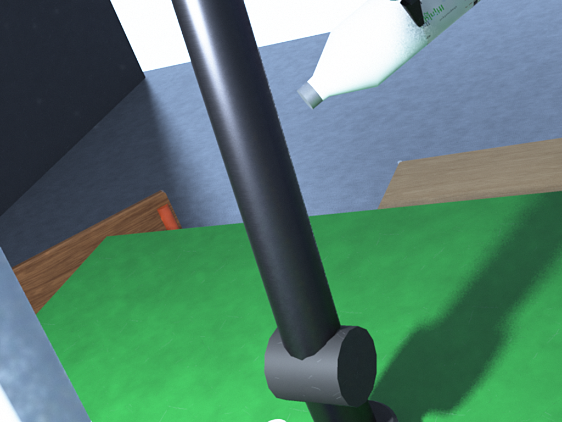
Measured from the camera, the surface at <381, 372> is 42.5 inches away.
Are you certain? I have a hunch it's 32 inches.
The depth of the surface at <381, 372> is 42.5 inches.
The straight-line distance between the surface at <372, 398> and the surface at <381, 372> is 1.7 inches.
